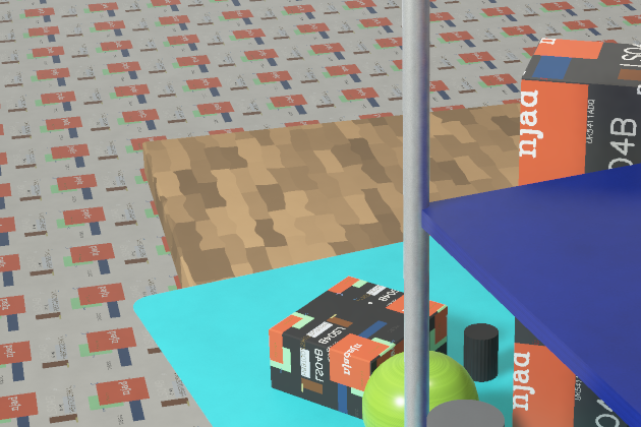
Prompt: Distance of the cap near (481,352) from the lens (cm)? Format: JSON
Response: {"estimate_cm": 91.5}

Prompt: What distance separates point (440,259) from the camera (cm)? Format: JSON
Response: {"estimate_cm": 107}

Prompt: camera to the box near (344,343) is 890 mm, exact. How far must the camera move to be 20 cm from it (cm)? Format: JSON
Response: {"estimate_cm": 69}

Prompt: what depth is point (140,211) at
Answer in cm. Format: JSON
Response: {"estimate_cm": 324.7}

